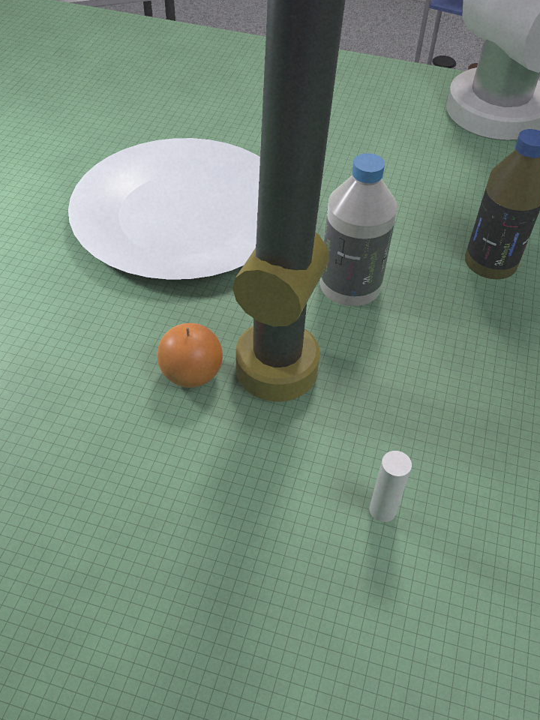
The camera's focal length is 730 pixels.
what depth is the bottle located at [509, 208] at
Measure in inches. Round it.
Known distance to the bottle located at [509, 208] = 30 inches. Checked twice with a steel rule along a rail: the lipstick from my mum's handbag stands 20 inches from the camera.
30 inches
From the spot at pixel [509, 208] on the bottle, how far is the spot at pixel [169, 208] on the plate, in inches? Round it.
16 inches
